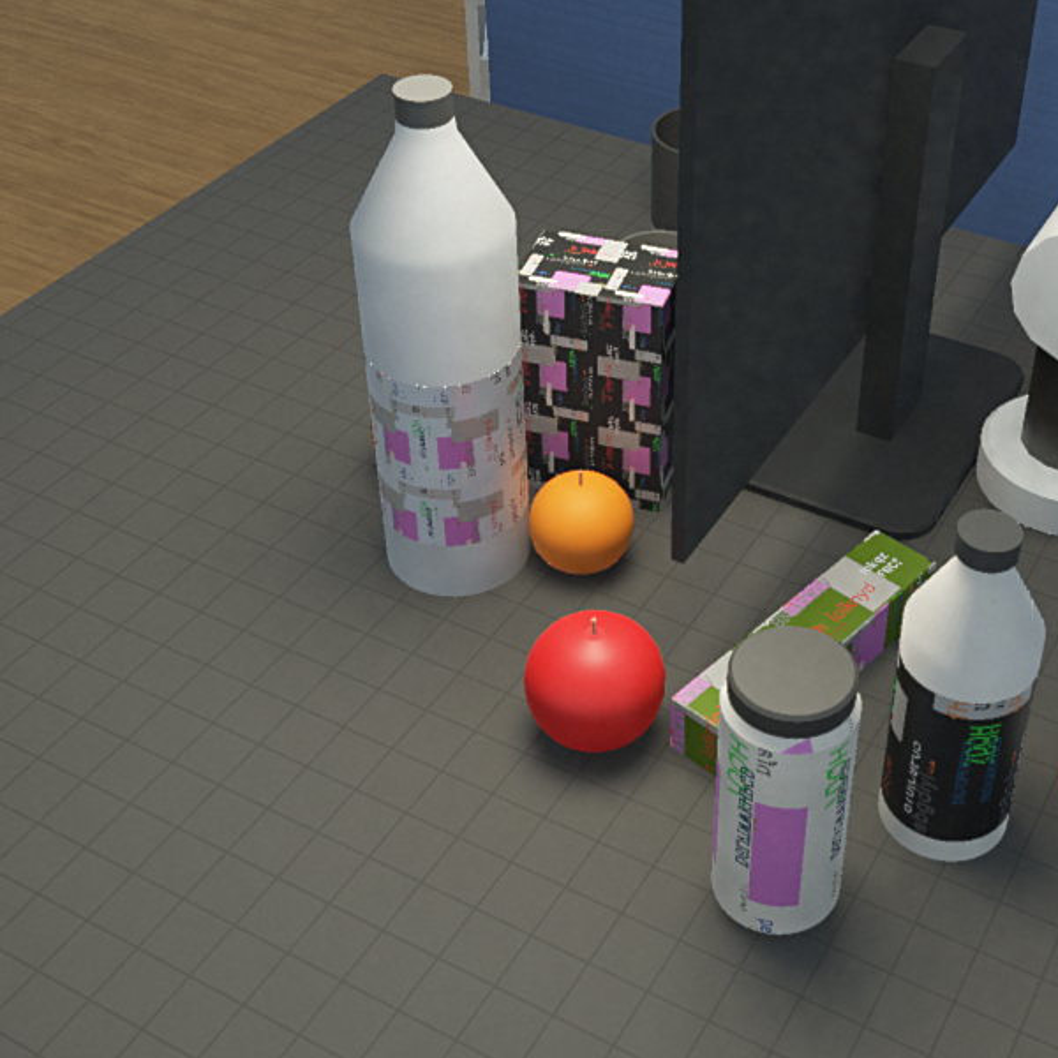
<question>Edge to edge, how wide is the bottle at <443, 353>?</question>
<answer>Approximately 8cm.</answer>
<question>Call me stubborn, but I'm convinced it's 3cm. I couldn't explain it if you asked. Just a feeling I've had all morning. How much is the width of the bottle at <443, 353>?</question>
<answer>Approximately 8cm.</answer>
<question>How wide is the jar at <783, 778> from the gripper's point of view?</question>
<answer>Approximately 6cm.</answer>
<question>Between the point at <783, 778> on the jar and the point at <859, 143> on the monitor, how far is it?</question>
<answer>Approximately 39cm.</answer>
